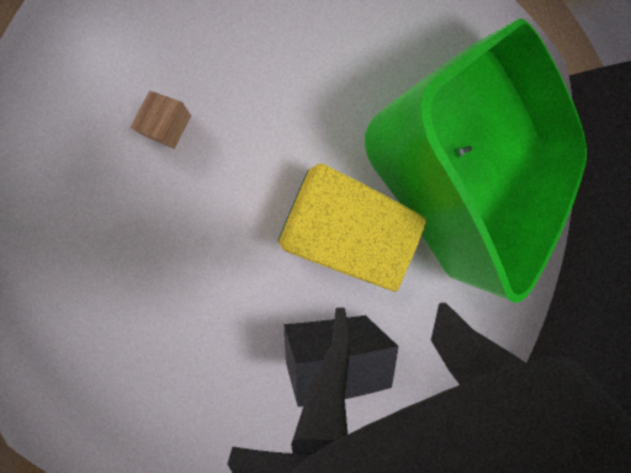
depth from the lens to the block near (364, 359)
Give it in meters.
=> 0.166 m.
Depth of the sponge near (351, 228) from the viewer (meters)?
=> 0.18 m.
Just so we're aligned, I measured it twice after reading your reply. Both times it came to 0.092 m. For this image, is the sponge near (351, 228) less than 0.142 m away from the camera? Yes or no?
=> Yes.
